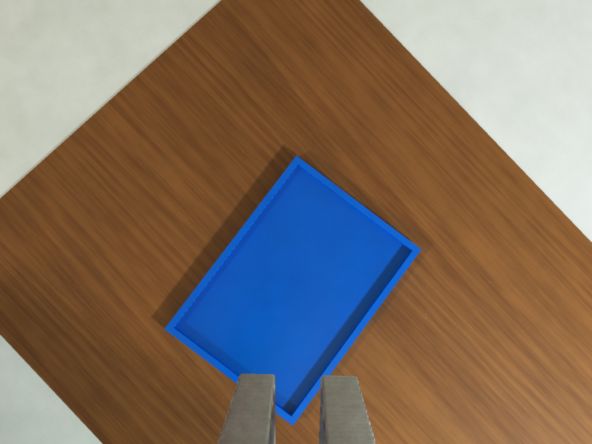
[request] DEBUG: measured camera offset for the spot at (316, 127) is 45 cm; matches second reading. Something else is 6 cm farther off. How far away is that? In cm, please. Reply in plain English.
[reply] That would be 51 cm.
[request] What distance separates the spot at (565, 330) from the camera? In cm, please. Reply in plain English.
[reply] That's 45 cm.
